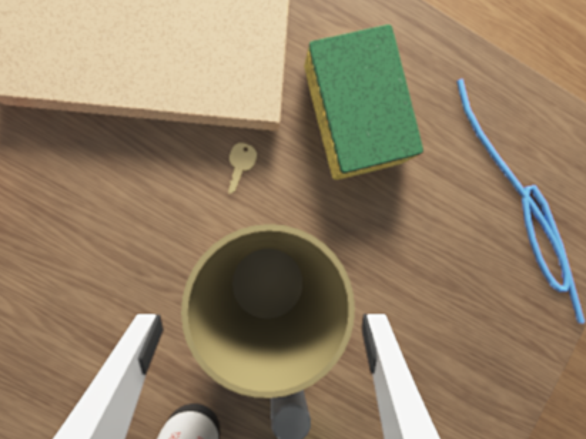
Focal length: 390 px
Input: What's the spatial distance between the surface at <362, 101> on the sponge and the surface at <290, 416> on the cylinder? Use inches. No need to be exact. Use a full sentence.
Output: Measured in 3D, the distance from the surface at <362, 101> on the sponge to the surface at <290, 416> on the cylinder is 9 in.
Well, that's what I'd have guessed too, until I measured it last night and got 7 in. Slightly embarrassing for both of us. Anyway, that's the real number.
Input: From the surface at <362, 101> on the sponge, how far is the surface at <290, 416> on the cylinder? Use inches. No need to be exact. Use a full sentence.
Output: Taking depth into account, the surface at <362, 101> on the sponge and the surface at <290, 416> on the cylinder are 7 in apart.
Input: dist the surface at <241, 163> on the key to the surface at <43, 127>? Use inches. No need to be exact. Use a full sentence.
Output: The vector from the surface at <241, 163> on the key to the surface at <43, 127> has a length of 5 in.
